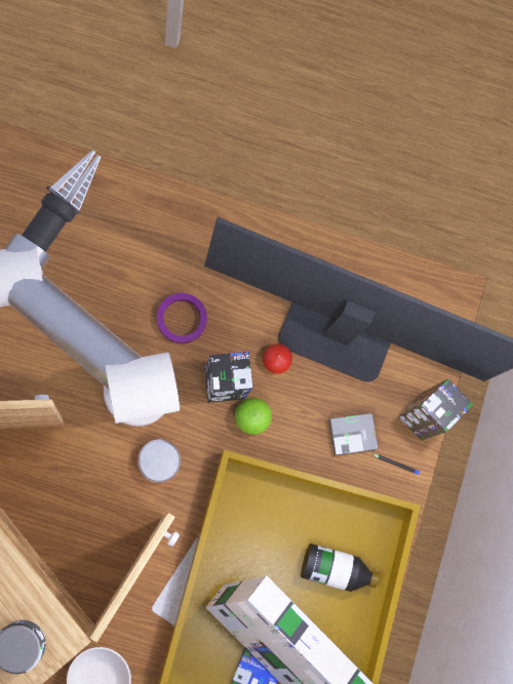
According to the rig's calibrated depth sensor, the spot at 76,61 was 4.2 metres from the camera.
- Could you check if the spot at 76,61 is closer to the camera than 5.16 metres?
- yes
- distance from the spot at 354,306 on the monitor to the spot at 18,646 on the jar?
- 1.03 metres
